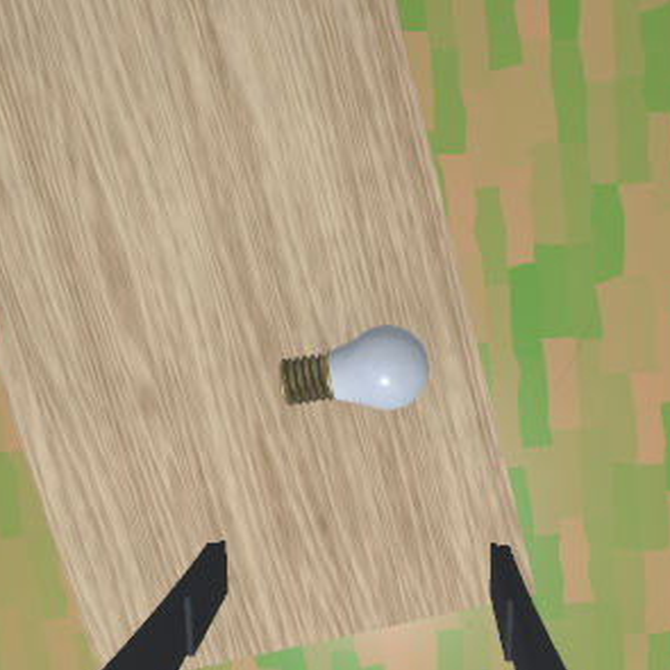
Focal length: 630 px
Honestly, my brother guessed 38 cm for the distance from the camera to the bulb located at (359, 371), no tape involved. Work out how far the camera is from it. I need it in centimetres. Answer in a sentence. The distance from the camera to the bulb located at (359, 371) is 30.9 cm.
